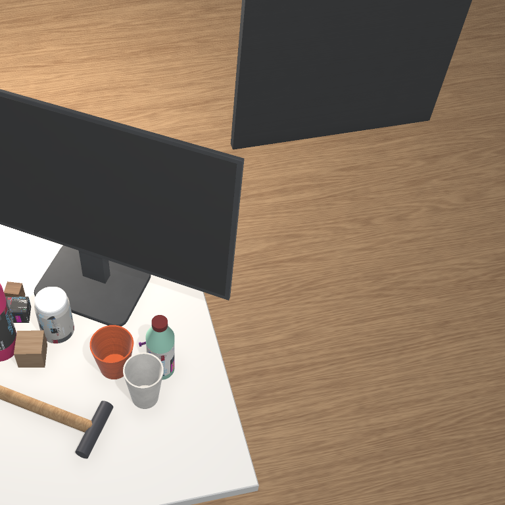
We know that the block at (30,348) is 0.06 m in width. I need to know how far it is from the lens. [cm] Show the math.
Actual span ~ 6.0 cm, as given
Edges: (14, 349), (47, 349)
Apparent span = 47 - 14 = 33 px
Focal length ~ 740 px
Depth = focal length * actual span / apparent span = 740 * 6.0 / 33 = 134.5 cm
